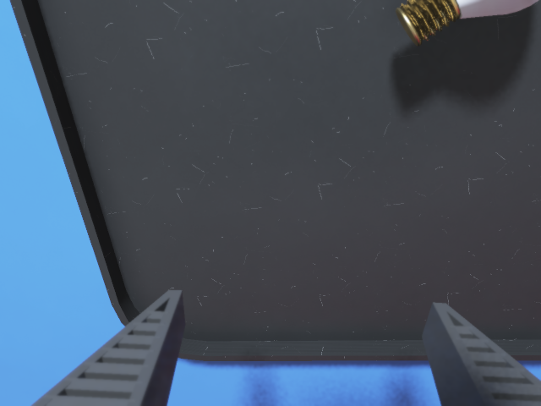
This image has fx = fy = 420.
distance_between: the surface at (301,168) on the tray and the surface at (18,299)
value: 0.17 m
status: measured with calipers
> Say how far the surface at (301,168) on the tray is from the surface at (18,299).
0.17 m
